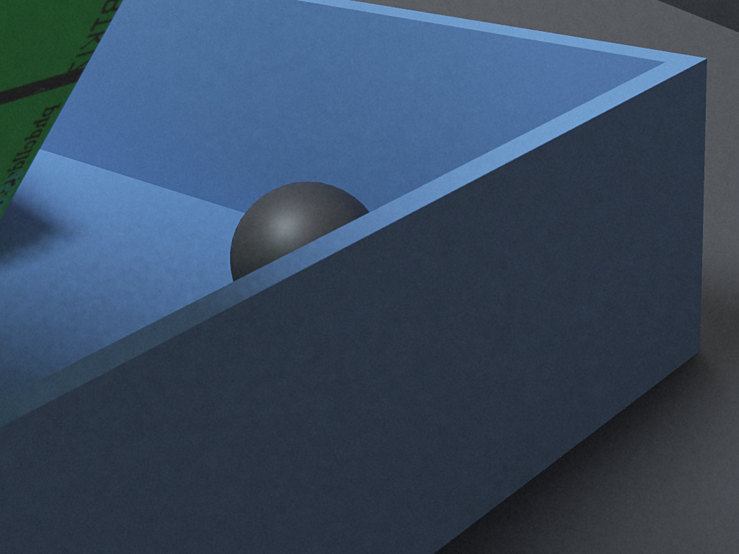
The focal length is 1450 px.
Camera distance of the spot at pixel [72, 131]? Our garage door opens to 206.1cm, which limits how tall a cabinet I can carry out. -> 50.2cm
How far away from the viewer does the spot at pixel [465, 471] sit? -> 29.5cm
